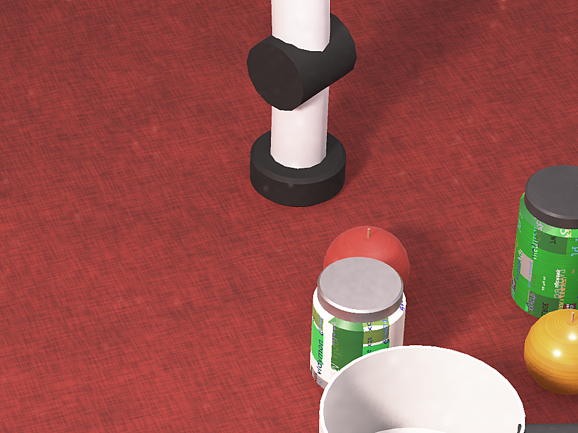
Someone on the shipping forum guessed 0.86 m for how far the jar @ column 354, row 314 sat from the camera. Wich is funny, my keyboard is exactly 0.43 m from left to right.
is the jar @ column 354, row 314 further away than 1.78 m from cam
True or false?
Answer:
True
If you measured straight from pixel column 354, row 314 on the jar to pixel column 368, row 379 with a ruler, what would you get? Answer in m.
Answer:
0.06 m
